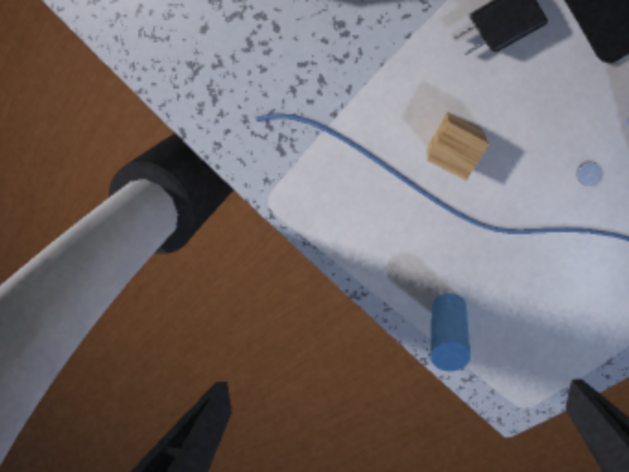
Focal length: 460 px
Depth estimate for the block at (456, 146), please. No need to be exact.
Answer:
29 centimetres
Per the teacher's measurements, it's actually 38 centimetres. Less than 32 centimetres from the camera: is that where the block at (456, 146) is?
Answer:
no
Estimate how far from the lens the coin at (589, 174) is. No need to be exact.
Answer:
39 centimetres
